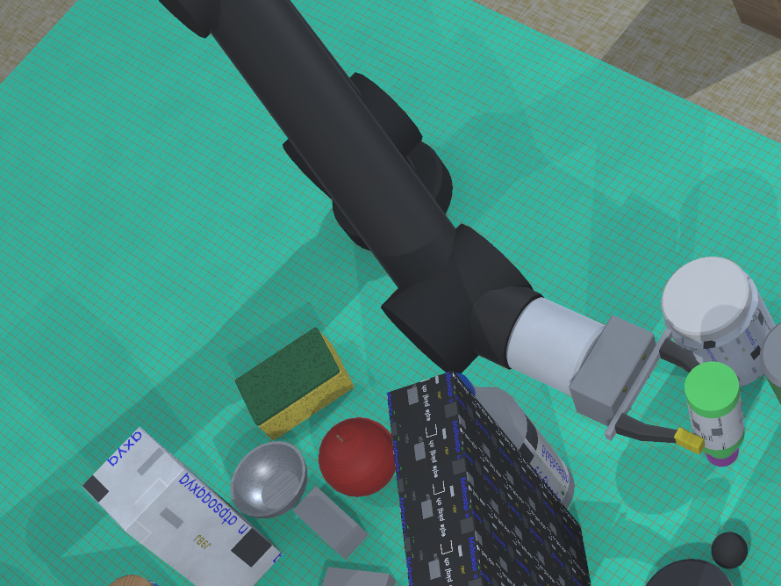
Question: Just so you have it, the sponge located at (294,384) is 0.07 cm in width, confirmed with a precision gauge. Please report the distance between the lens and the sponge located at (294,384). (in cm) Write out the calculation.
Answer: 0.07 cm can't be right, so I'll go by the picture.
Real span ≈ 7.2 cm
Edge pixels: (273, 354), (313, 413)
Span in pixels = sqrt((313 - 273)^2 + (413 - 354)^2) = 71 px
Focal length ≈ 1880 px
Depth = focal length * real span / span in pixels = 1880 * 7.2 / 71 = 190.6 cm
